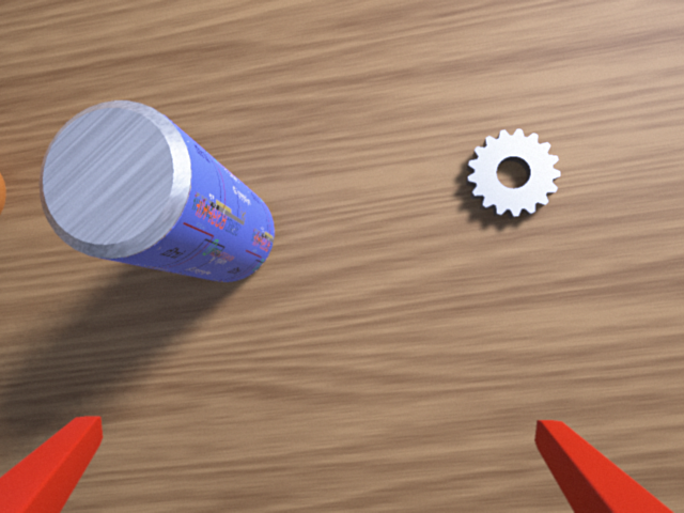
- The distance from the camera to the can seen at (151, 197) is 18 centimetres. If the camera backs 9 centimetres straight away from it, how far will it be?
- 27 centimetres.
